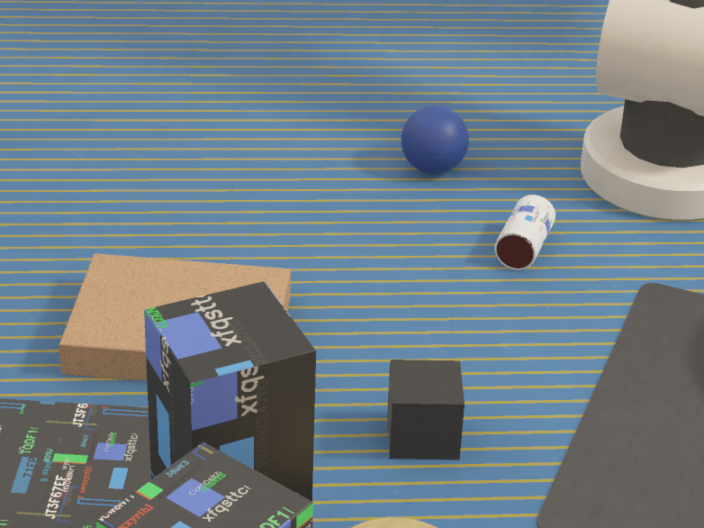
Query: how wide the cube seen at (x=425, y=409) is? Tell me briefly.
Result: Width-wise, the cube seen at (x=425, y=409) comes in at 0.05 meters.
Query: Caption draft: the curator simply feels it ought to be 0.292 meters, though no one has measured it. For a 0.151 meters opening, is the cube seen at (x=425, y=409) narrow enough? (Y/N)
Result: Y
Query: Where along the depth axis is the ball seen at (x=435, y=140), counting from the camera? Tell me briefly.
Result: The range from the camera to the ball seen at (x=435, y=140) is 1.422 meters.
